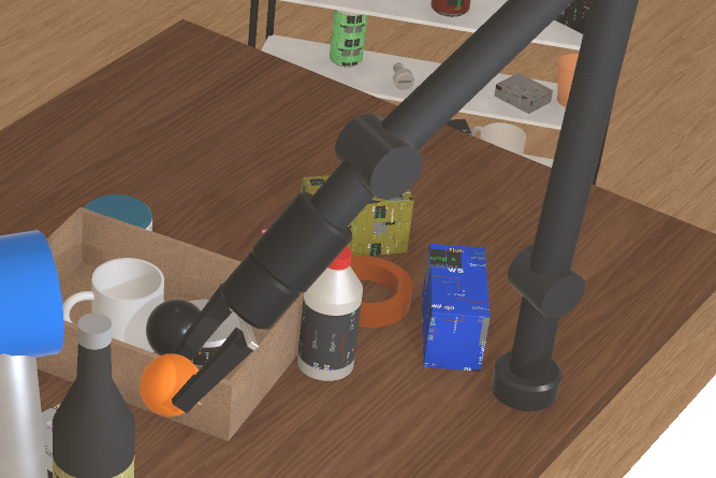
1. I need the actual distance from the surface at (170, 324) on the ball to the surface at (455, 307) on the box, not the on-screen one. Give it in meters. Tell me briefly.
Just about 0.32 meters.
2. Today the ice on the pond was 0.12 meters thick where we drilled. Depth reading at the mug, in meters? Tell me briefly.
Estimated at 2.13 meters.
